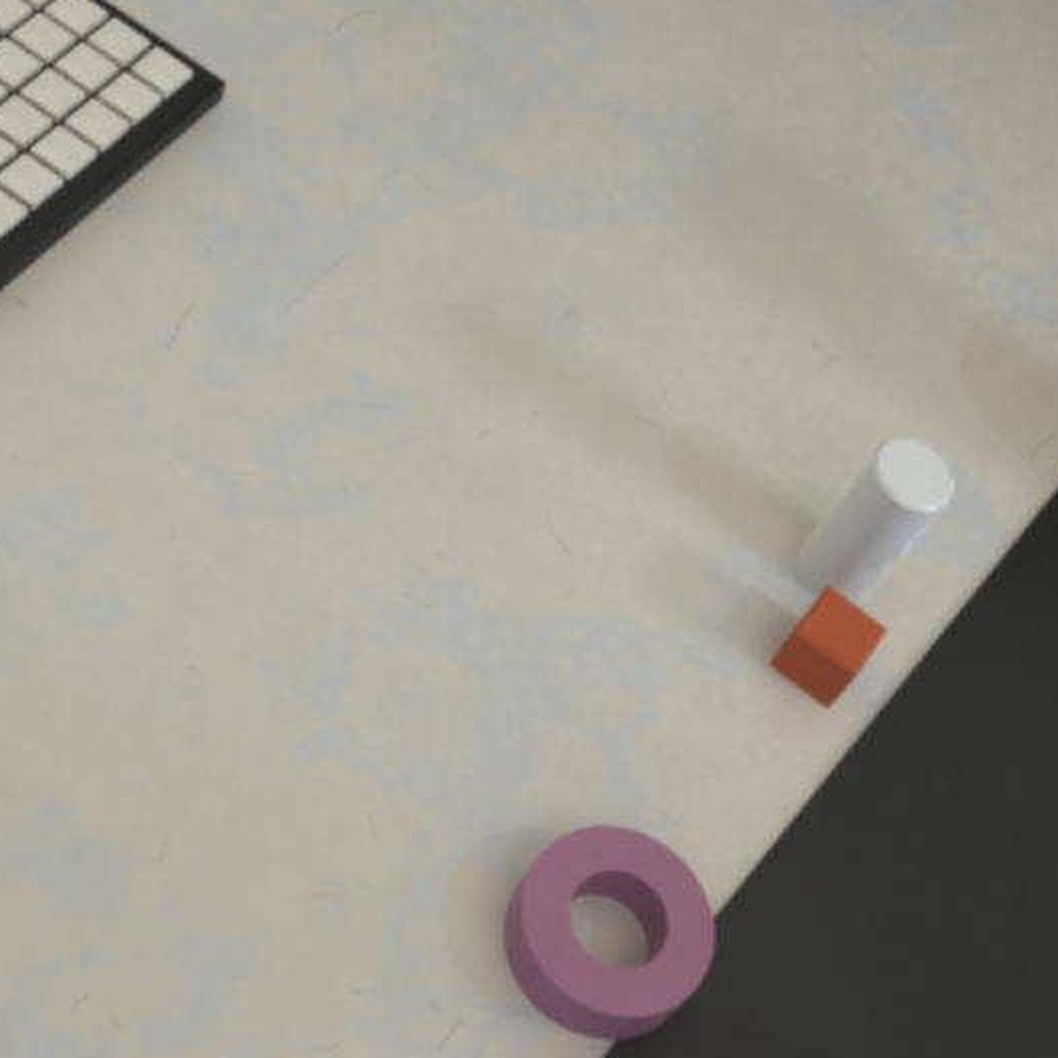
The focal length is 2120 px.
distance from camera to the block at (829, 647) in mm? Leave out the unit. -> 723
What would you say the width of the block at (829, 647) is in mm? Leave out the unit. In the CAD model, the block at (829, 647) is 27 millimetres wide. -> 27
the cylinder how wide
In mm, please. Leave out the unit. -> 30
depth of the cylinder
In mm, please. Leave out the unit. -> 774
